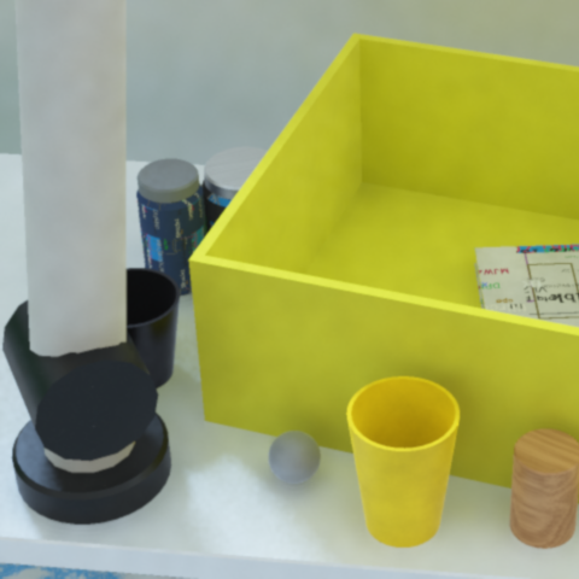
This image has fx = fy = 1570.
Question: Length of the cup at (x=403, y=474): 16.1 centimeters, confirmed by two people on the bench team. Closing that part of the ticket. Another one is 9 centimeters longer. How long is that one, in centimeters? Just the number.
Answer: 25.1

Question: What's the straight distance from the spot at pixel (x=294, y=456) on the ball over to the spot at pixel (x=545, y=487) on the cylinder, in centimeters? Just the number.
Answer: 25.1

